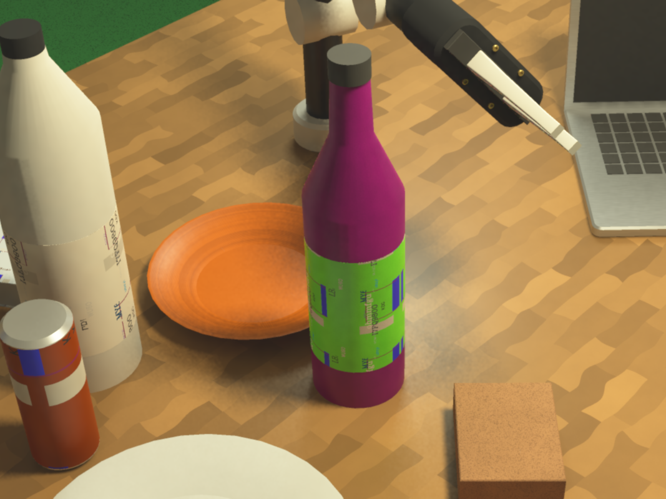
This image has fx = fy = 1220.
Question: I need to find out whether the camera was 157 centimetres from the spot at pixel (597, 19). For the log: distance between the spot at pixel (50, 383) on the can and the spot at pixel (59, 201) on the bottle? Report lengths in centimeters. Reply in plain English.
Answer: Close to 13.1 centimetres.

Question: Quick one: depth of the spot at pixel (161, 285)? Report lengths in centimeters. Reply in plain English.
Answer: Roughly 108.3 centimetres.

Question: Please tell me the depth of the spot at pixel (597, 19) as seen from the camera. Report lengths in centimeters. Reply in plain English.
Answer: The depth is 124.7 centimetres.

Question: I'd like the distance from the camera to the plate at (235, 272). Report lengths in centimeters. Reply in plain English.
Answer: Depth: 111.5 centimetres.

